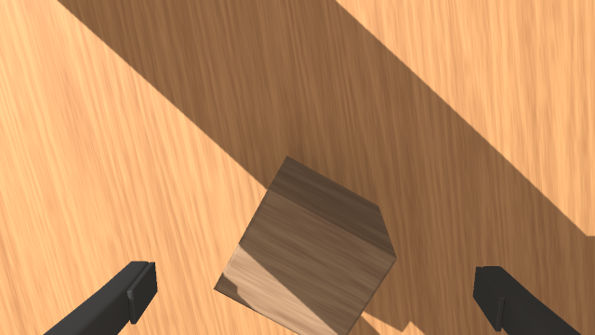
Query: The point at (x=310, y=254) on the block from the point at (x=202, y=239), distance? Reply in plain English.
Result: Straight-line distance, the point at (x=310, y=254) on the block to the point at (x=202, y=239): 9 cm.
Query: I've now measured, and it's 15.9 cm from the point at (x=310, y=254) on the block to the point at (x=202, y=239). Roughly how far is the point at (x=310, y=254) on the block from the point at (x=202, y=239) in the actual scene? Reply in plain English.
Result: The point at (x=310, y=254) on the block and the point at (x=202, y=239) are 15.9 cm apart.
